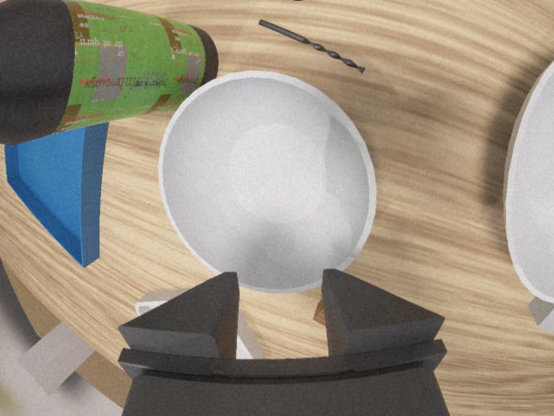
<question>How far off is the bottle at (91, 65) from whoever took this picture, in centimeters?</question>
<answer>7.2 cm</answer>
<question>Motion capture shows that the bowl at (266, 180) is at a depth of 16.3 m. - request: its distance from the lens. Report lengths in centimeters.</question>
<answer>I think there's been a mix-up: it looks like 16.3 cm, not 16.3 m.</answer>
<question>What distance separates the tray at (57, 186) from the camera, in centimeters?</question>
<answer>24.7 cm</answer>
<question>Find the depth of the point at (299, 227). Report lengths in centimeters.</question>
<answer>16.5 cm</answer>
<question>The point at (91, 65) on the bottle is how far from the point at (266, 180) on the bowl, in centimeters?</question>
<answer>11.2 cm</answer>
